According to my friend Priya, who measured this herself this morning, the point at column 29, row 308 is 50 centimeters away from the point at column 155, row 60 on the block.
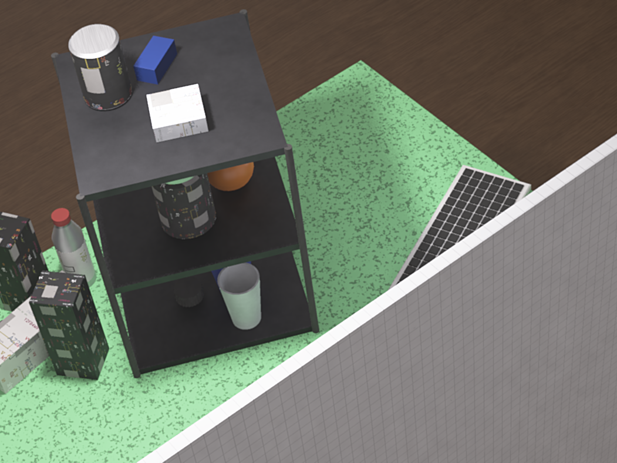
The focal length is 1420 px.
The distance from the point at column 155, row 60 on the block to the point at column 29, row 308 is 50 centimeters.
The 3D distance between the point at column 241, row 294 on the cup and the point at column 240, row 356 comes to 12 centimeters.
